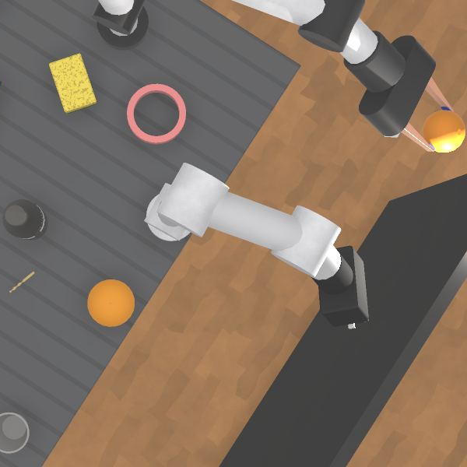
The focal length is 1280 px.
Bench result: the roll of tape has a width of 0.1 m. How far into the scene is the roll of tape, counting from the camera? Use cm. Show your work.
Real size: about 10.0 cm, as given
Edge pixels: (127, 114), (185, 114)
Size in the image = 185 - 127 = 58 px
Depth = focal length * real size / size in the image = 1280 * 10.0 / 58 = 220.7 cm
